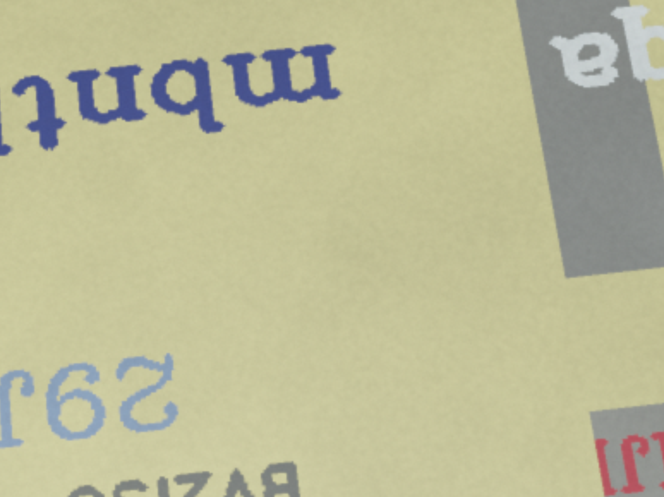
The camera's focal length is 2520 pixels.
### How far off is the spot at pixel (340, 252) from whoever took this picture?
The scene depth at the spot at pixel (340, 252) is 26.7 centimetres.

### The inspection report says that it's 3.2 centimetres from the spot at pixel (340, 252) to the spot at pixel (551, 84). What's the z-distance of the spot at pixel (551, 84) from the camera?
The camera sees the spot at pixel (551, 84) at a depth of 28.5 centimetres.

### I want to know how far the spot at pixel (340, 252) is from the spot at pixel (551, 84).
Between the spot at pixel (340, 252) and the spot at pixel (551, 84), the distance is 3.2 centimetres.

